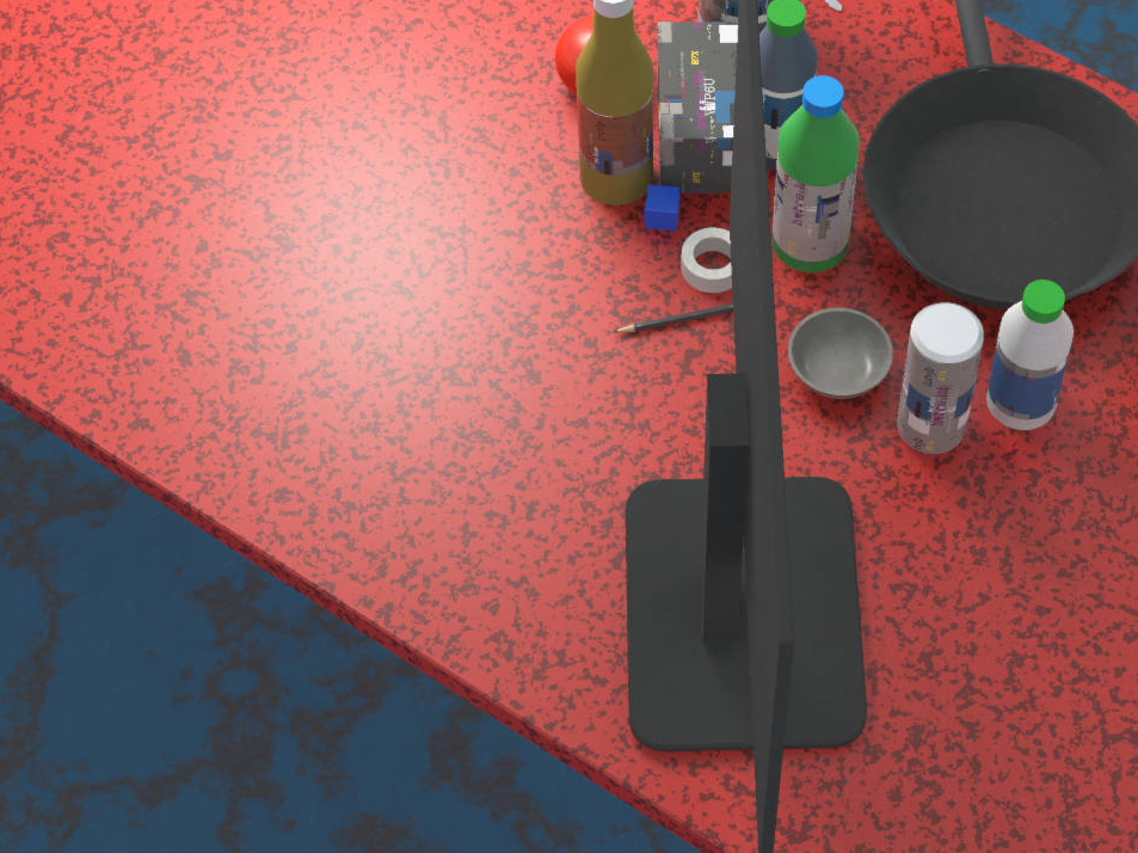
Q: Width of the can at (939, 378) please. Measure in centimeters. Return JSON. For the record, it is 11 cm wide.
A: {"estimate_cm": 11}
